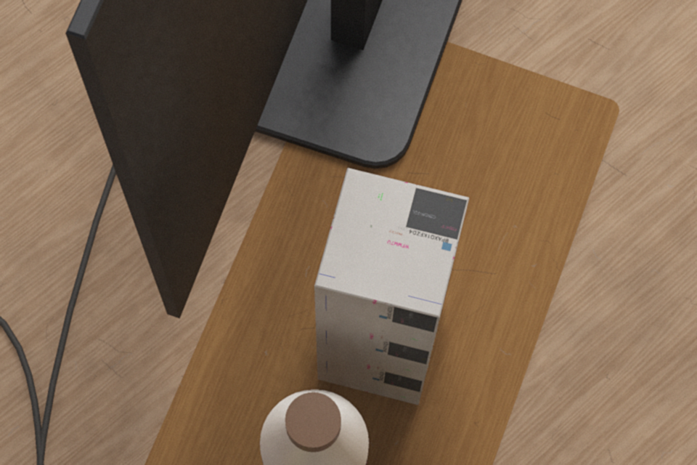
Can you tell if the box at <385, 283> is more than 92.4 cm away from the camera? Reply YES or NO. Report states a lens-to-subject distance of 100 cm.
YES
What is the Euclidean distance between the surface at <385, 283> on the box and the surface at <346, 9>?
35 cm
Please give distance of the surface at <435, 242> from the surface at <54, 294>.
40.1 cm
